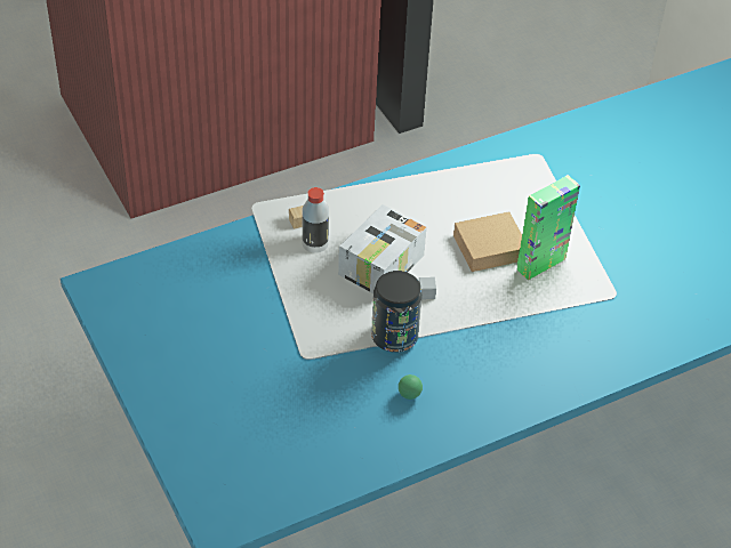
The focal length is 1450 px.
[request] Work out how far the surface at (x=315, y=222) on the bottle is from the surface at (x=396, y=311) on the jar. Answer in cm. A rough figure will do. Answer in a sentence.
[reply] Between the surface at (x=315, y=222) on the bottle and the surface at (x=396, y=311) on the jar, the distance is 29 cm.
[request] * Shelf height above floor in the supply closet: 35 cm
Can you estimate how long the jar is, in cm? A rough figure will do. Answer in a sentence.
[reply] The true length of the jar, not its pixel size, is 15 cm.
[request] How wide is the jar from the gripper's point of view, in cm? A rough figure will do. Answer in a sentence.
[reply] Width-wise, the jar comes in at 8 cm.
